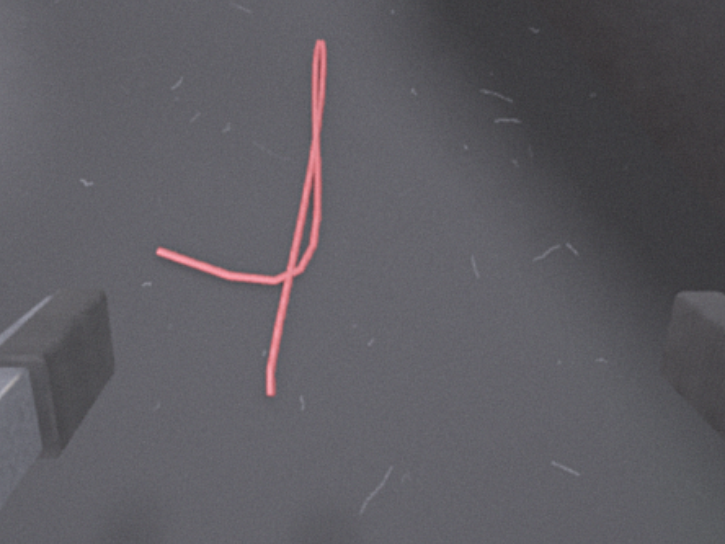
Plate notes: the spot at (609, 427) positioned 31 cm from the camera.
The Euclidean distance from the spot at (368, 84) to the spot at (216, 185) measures 11 cm.
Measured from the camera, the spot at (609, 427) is 31 cm away.
